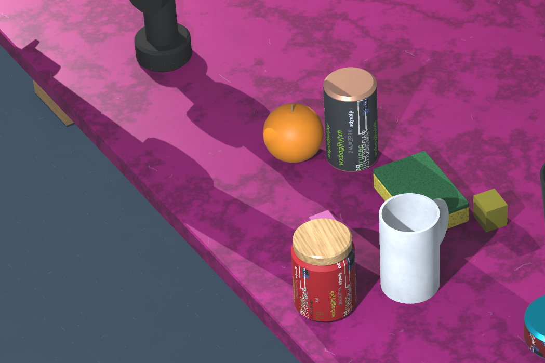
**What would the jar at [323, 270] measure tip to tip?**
0.4 feet.

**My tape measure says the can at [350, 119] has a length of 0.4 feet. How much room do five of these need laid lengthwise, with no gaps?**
2 feet.

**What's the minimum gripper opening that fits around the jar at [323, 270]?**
0.2 feet.

